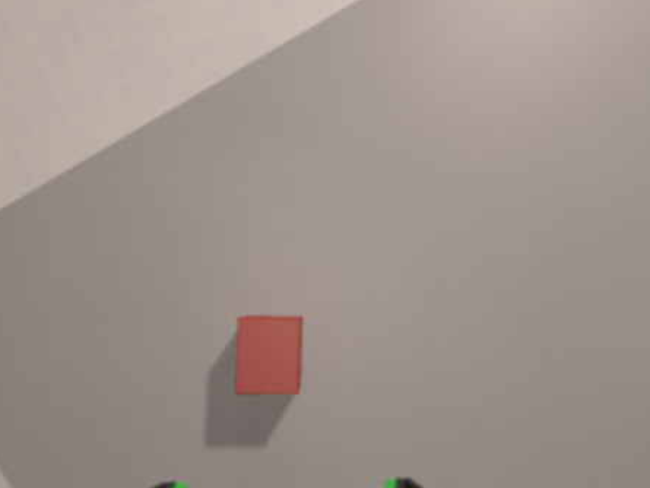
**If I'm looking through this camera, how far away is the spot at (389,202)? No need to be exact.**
27 cm

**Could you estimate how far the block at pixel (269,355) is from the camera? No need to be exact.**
23 cm

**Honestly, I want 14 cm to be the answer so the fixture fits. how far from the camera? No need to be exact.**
23 cm

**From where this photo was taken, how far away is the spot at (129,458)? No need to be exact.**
26 cm

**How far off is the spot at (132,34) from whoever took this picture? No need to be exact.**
28 cm

